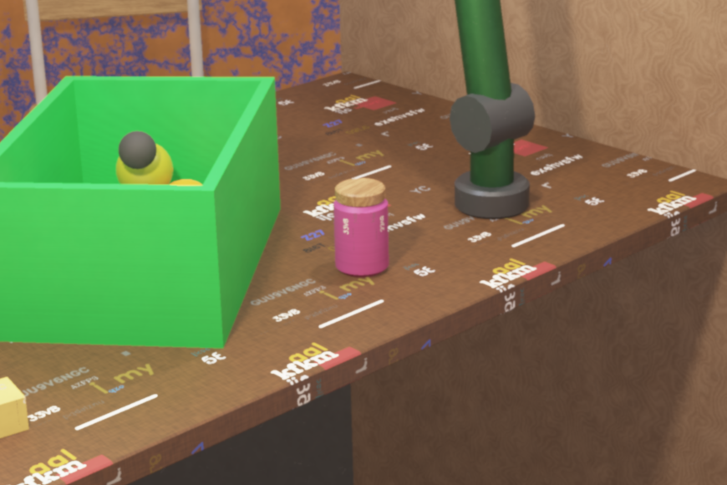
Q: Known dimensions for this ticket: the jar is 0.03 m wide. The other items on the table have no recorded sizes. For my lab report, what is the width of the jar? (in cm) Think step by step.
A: Actual size = 3.0 cm (your figure)
So the width is 3.0 cm.
